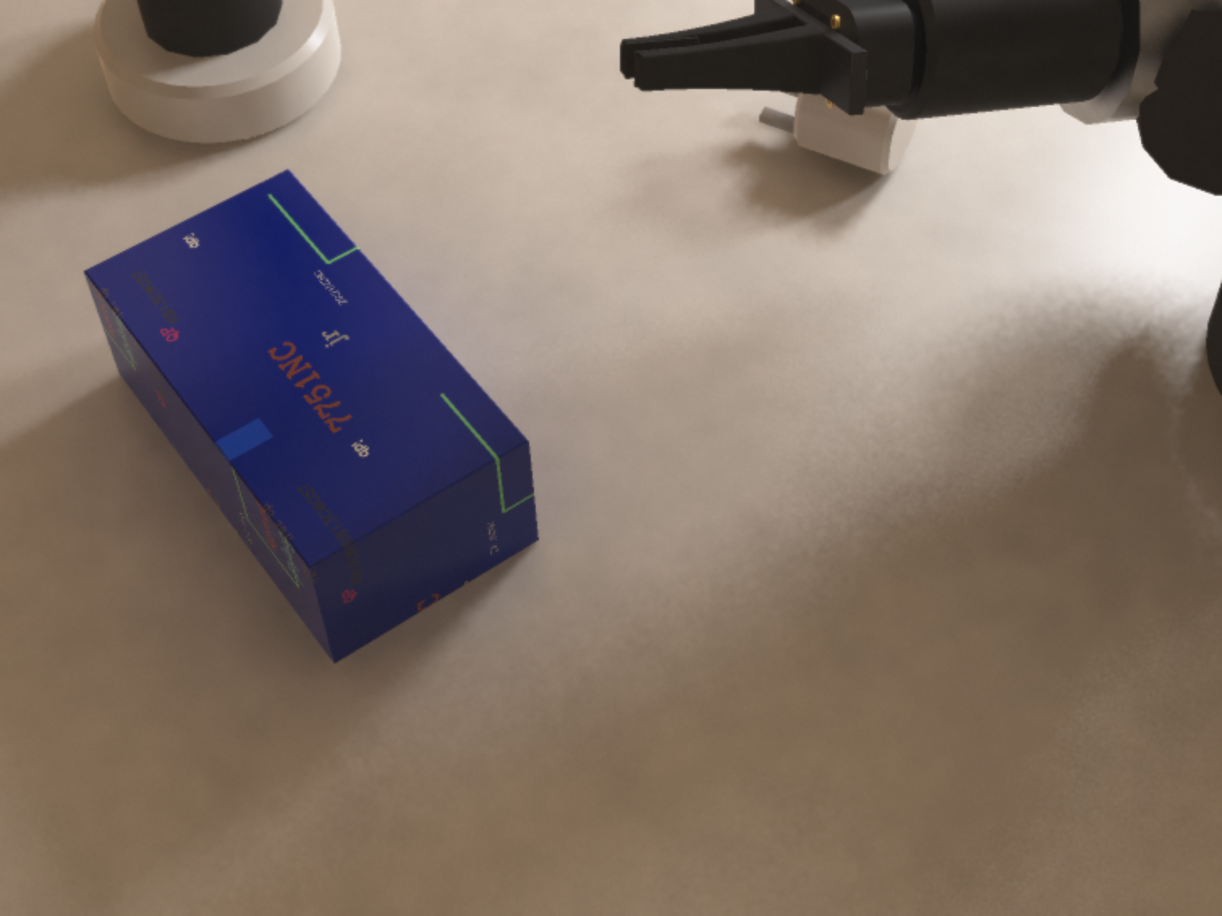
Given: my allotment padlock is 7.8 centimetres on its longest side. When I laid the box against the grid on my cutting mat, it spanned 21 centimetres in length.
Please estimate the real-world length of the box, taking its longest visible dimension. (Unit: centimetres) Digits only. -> 21
